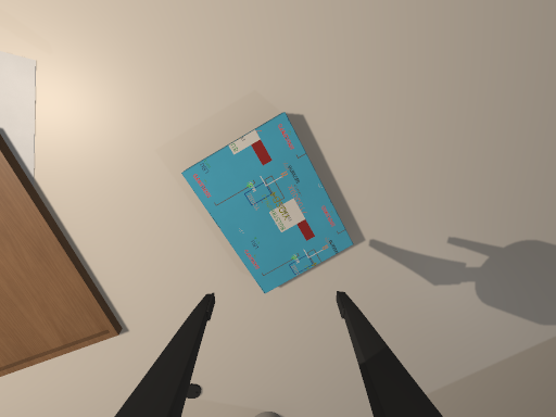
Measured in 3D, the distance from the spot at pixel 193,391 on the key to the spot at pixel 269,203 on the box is 12.2 in.
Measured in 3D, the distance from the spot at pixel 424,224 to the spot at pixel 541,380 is 15.9 in.
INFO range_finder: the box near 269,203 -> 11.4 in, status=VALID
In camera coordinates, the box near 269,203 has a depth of 11.4 in.
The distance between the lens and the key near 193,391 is 14.8 in.
